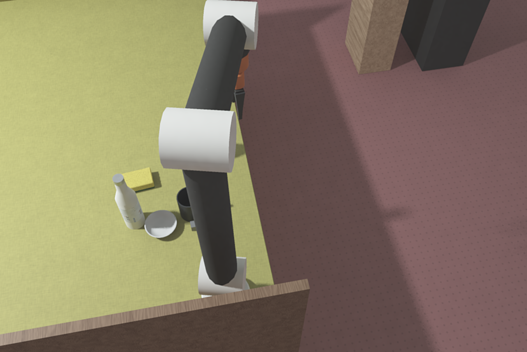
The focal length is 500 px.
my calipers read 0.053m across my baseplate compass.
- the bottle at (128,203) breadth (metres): 0.06
